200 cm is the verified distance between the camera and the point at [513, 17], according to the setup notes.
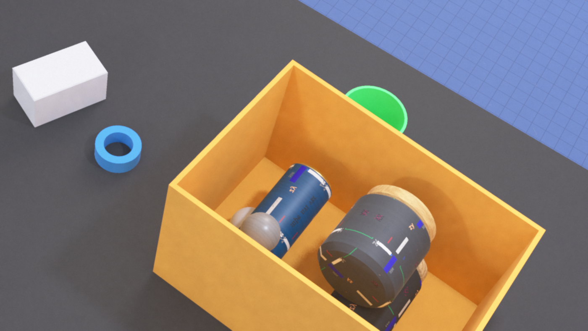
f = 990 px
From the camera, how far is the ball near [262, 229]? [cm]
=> The depth of the ball near [262, 229] is 82.6 cm.
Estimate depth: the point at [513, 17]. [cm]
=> In camera coordinates, the point at [513, 17] has a depth of 200 cm.
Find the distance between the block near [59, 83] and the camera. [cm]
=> The block near [59, 83] is at a depth of 94.4 cm.
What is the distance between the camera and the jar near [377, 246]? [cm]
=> The camera is separated from the jar near [377, 246] by 80.5 cm.
